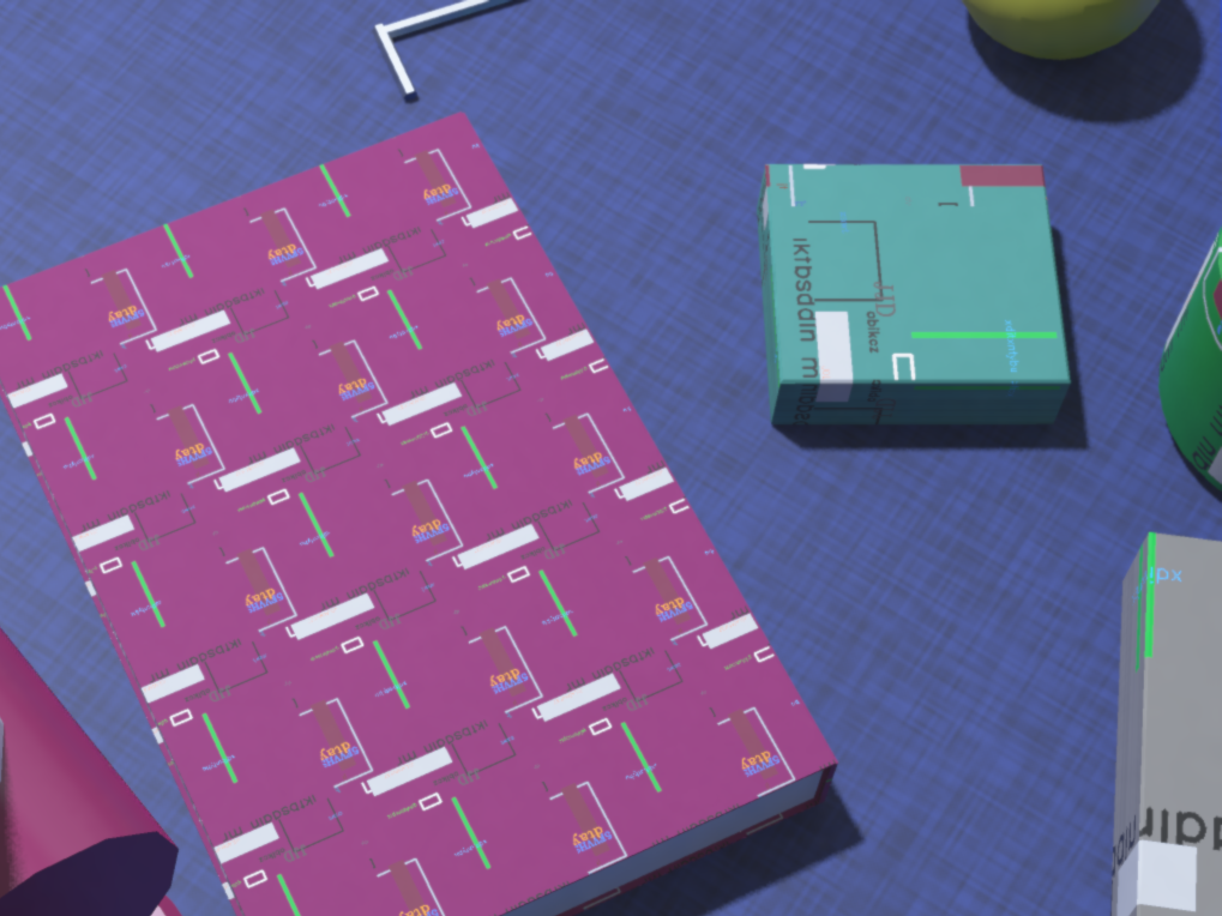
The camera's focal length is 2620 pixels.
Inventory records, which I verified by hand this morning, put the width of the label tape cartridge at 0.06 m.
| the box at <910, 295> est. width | 0.09 m |
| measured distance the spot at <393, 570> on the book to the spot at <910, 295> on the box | 0.18 m |
